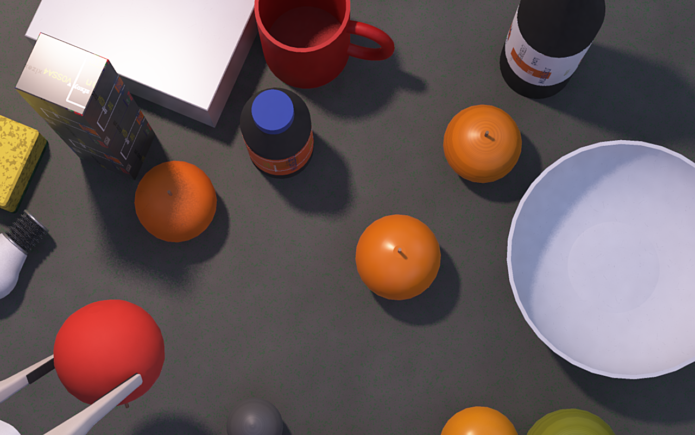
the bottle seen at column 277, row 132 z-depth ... 95.7 cm.
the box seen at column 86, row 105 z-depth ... 85.6 cm.
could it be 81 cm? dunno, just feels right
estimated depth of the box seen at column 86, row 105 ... 85.6 cm.
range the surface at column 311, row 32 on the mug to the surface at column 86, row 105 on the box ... 27.4 cm.
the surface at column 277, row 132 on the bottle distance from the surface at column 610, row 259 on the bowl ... 28.8 cm.
